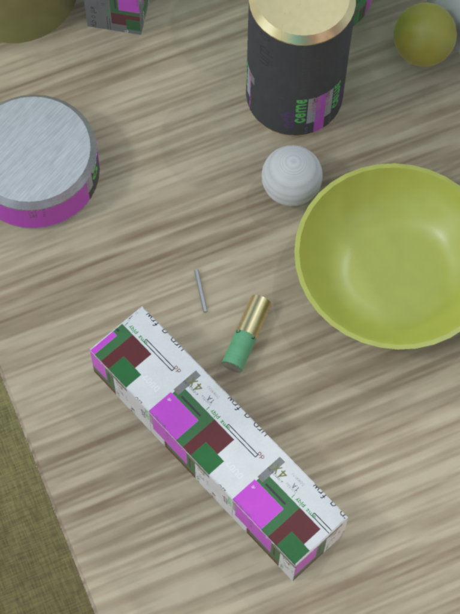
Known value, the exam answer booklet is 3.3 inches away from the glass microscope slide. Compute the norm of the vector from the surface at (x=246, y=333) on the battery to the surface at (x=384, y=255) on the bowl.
4.3 inches
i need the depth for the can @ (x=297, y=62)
39.3 inches
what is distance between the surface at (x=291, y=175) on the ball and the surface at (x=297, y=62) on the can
3 inches
